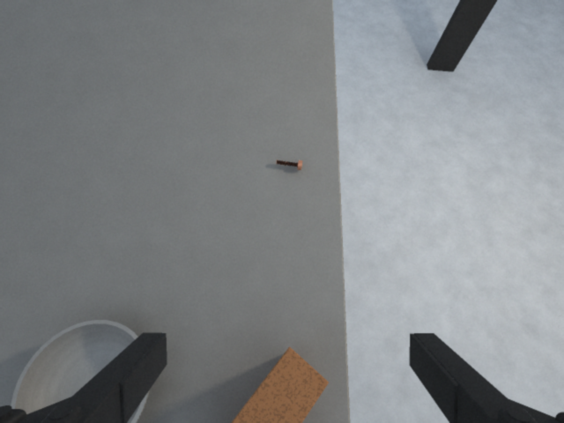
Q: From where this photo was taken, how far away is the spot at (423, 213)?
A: 1.072 m
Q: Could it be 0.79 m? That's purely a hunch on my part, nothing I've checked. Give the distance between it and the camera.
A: 1.072 m
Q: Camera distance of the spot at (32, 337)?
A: 0.273 m
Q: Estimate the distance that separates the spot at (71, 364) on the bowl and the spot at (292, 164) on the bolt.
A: 0.28 m
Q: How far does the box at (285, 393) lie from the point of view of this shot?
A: 0.21 m
